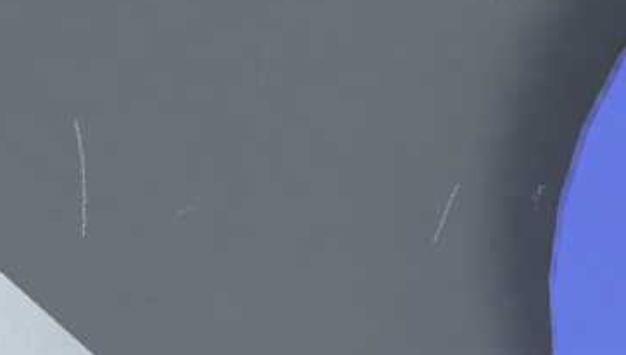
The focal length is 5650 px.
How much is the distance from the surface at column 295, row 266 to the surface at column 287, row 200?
8 mm.

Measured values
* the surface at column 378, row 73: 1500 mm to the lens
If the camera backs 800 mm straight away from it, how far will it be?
2300 mm.

